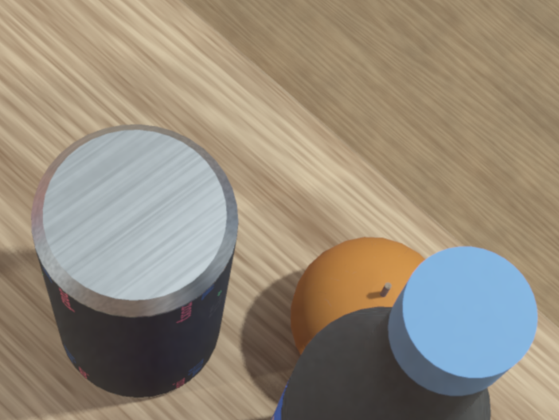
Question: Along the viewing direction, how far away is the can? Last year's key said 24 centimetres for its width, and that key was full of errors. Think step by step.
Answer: Real size: about 6.3 cm
Opposite edges: (46, 286), (236, 232)
Apparent size = sqrt((236 - 46)^2 + (286 - 232)^2) = 198 px
Focal length: about 1180 px
Distance = focal length * real size / apparent size = 1180 * 6.3 / 198 = 37.5 cm
